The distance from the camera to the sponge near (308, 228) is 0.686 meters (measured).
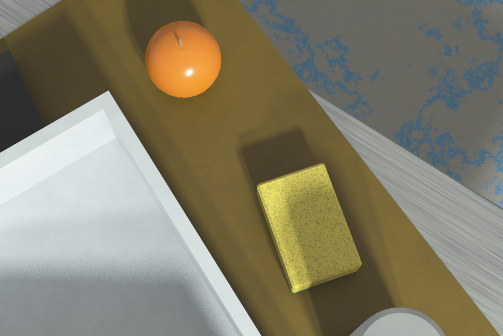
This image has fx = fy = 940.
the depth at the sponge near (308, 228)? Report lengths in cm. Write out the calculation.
Depth ≈ 68.6 cm (from the question)
No estimate is needed, so the answer is 68.6 cm.
